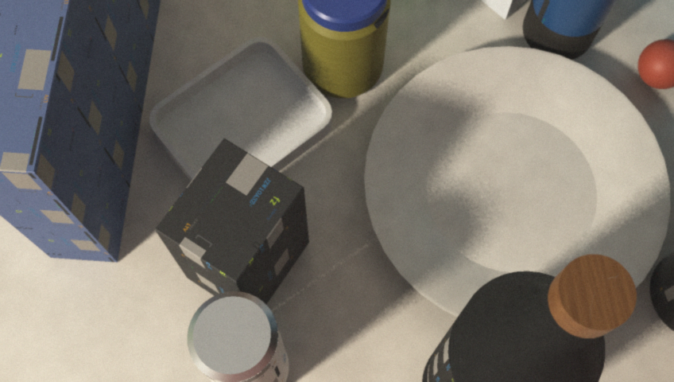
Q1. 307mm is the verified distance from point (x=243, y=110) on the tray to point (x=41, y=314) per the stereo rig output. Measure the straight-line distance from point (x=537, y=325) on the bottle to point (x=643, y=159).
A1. I get 467mm.

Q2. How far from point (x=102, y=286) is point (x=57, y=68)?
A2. 287mm

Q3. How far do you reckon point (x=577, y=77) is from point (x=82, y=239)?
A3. 557mm

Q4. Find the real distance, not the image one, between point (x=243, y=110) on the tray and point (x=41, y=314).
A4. I get 307mm.

